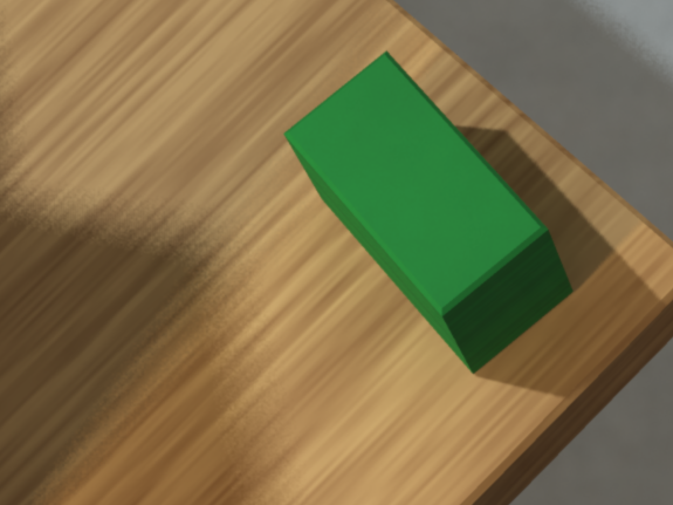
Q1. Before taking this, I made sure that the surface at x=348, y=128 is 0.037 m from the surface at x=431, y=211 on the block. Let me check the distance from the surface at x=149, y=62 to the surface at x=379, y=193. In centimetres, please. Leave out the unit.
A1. 12.6

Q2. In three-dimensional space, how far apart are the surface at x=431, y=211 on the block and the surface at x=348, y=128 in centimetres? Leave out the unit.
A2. 3.7

